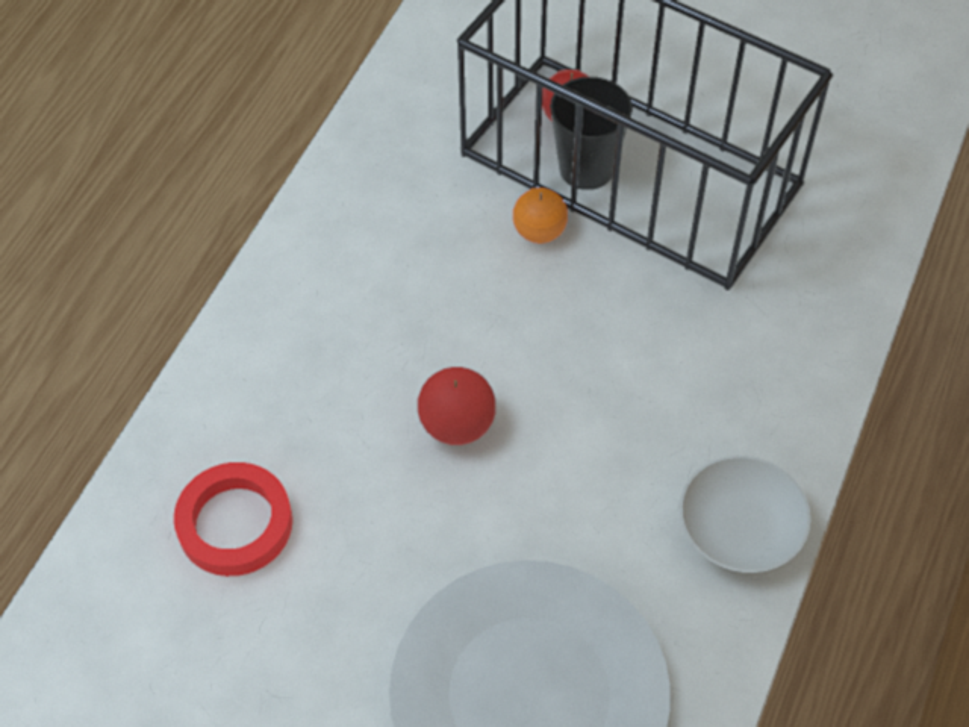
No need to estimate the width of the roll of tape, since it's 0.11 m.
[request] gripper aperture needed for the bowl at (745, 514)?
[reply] 0.12 m
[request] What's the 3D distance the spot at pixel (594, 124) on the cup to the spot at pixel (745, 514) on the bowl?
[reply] 0.49 m
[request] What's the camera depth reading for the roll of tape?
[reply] 1.43 m
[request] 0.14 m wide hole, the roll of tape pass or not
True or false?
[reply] true
